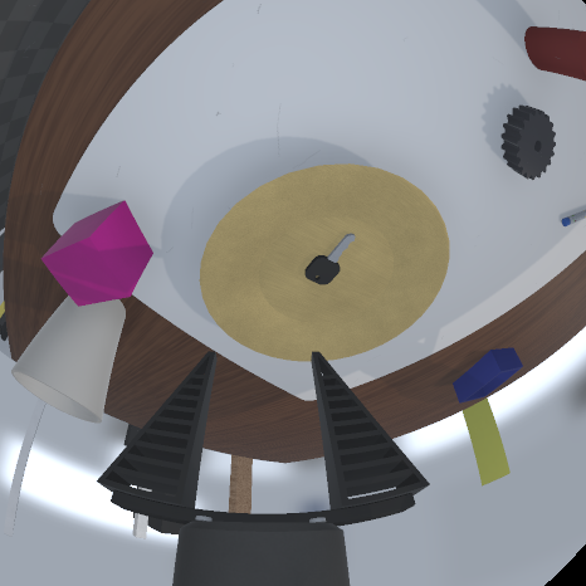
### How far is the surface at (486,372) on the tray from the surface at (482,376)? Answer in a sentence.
The distance from the surface at (486,372) on the tray to the surface at (482,376) is 10 millimeters.

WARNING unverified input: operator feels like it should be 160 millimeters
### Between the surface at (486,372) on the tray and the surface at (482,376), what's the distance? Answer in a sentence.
The 3D distance between the surface at (486,372) on the tray and the surface at (482,376) comes to 10 millimeters.

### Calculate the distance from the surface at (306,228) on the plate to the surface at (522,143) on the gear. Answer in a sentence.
As the crow flies, the surface at (306,228) on the plate to the surface at (522,143) on the gear is 164 millimeters.

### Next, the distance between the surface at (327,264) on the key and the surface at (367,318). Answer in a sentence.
The segment joining the surface at (327,264) on the key and the surface at (367,318) has a length of 74 millimeters.

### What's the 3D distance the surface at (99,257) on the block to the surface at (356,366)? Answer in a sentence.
As the crow flies, the surface at (99,257) on the block to the surface at (356,366) is 280 millimeters.

